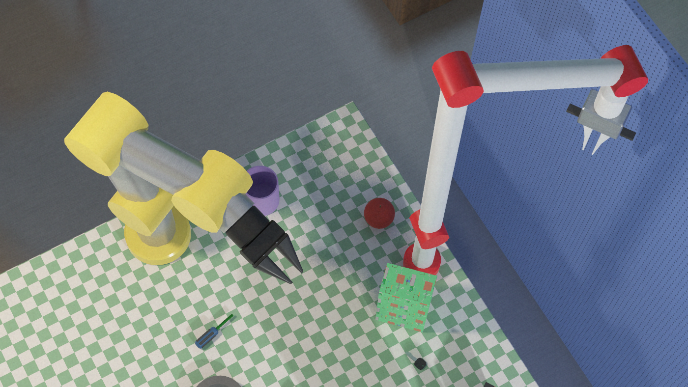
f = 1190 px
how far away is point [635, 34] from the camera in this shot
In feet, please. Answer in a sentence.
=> The camera is 6.9 feet from point [635, 34].
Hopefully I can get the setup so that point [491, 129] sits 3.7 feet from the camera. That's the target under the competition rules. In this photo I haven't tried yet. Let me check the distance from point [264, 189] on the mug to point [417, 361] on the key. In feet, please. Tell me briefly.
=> About 1.6 feet, straight-line.
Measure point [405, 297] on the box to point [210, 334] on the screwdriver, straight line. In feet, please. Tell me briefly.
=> Somewhere around 1.4 feet.
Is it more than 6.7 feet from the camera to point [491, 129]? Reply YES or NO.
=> YES
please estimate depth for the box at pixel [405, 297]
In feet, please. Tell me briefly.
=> Maybe 7.5 feet.
